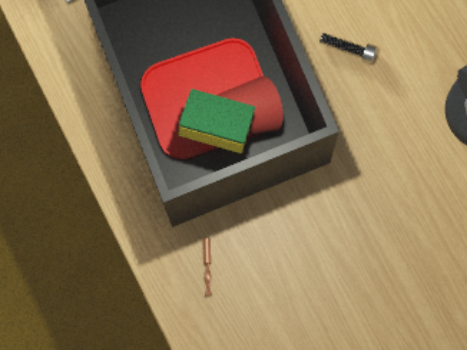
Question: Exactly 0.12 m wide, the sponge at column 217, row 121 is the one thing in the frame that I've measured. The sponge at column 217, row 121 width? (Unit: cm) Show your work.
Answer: True size ≈ 12.0 cm (your figure)
Answer: 12.0 cm
